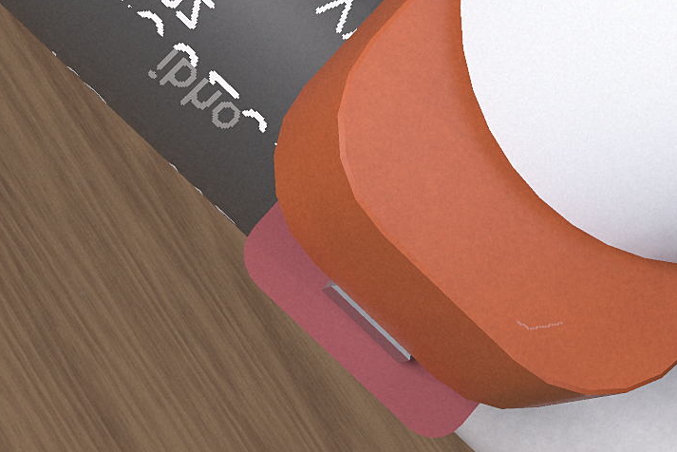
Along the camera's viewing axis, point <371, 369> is 32 cm out.
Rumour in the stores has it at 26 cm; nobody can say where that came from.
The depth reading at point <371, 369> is 32 cm.
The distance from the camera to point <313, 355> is 134.8 cm.
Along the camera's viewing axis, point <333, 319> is 31.9 cm out.
